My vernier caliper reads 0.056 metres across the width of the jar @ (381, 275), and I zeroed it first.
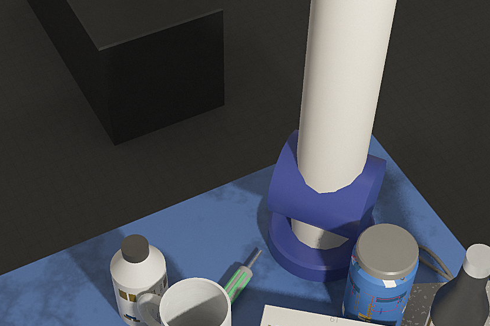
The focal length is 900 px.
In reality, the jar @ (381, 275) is 0.056 metres wide.
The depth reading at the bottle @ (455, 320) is 0.738 metres.
